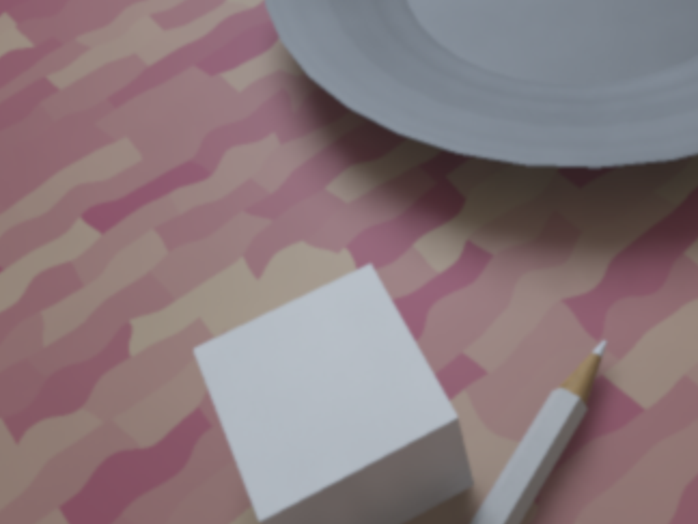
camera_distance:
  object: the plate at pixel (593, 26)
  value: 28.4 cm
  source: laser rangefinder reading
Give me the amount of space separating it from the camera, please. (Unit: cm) The answer is 28.4 cm.
